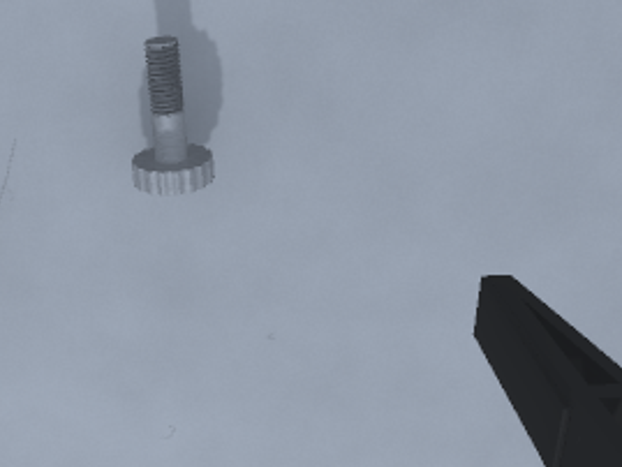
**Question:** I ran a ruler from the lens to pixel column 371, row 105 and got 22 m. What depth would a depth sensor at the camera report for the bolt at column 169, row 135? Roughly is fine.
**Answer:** About 20 cm

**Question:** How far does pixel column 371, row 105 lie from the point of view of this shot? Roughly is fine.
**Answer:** 22 m can't be right. It looks like about 22 cm.

